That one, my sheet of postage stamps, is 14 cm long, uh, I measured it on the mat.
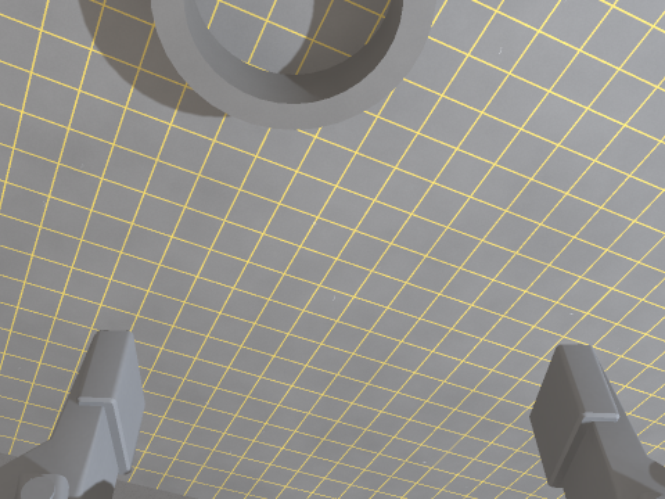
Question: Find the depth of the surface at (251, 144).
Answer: around 31.8 cm

